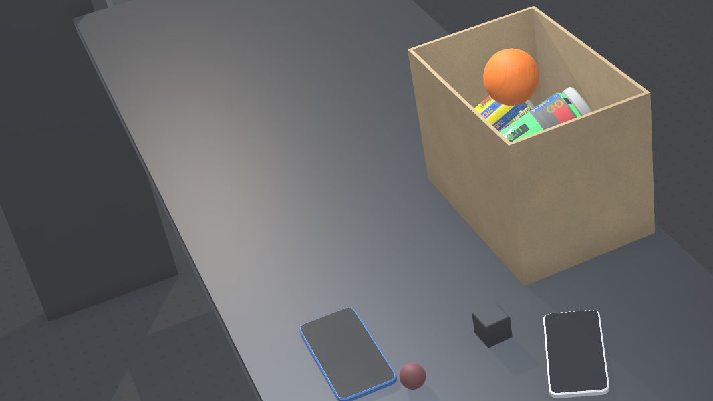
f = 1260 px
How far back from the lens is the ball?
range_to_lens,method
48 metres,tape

About 1.5 metres, going by the photo. Is 48 metres a typo?

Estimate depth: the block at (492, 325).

Looks like 1.54 metres.

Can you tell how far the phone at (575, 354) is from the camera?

It's 1.51 metres away.

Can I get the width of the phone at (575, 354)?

0.07 metres wide.

